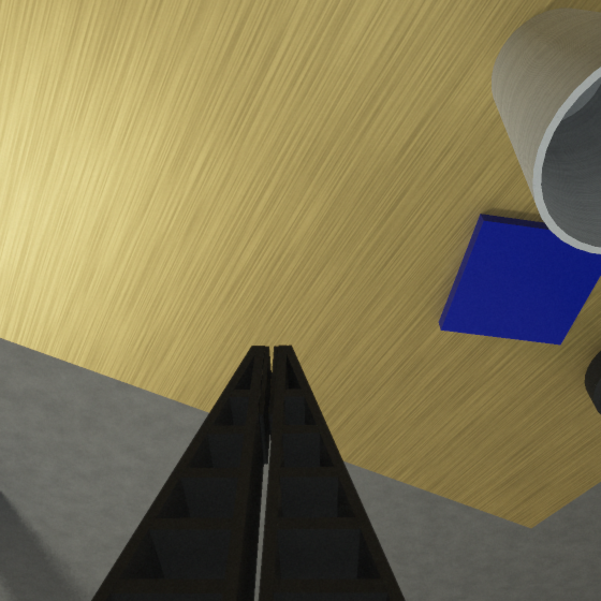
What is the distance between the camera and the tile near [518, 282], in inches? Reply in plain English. The camera sees the tile near [518, 282] at a depth of 14 in.
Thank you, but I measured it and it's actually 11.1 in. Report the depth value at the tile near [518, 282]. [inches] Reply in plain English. The tile near [518, 282] is at a depth of 11.1 in.
